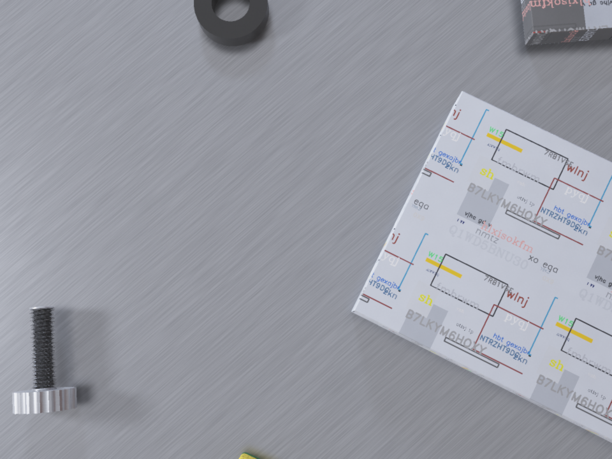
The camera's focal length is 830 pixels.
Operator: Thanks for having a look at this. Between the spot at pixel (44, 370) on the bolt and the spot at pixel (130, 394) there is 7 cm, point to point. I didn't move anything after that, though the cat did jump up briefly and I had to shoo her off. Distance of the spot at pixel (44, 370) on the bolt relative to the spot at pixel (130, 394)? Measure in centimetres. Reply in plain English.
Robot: Measured point to point, the spot at pixel (44, 370) on the bolt and the spot at pixel (130, 394) are 7 cm apart.
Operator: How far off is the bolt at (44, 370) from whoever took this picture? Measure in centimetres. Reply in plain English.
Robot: Measured from the camera, the bolt at (44, 370) is 63 cm away.
